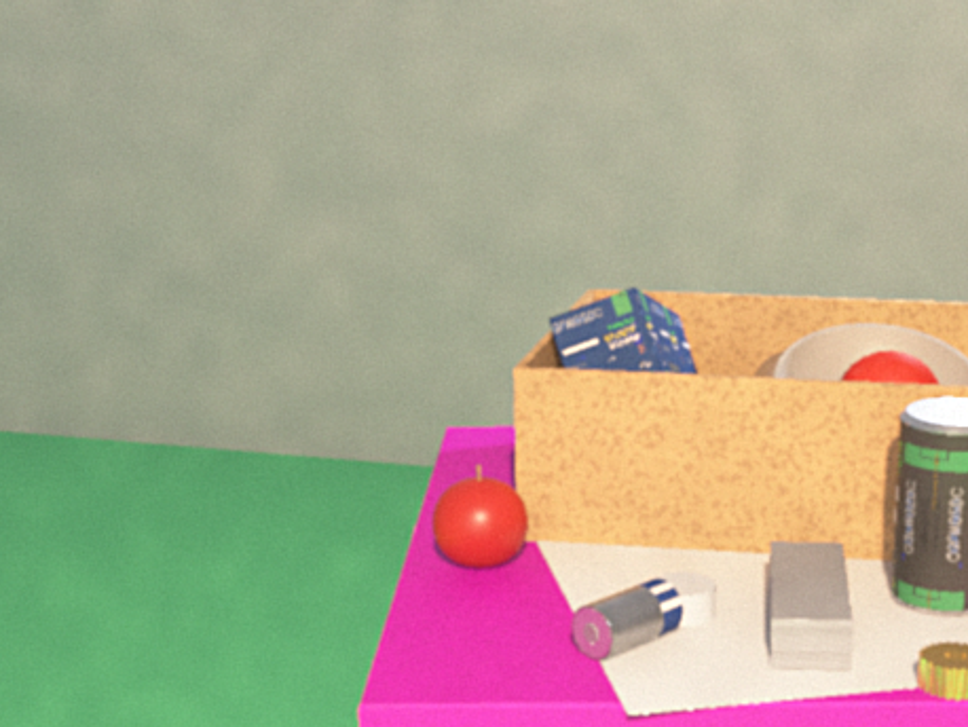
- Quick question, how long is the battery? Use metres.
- 0.067 meters
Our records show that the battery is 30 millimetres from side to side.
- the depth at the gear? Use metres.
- 1.01 meters
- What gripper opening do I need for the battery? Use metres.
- 0.03 meters
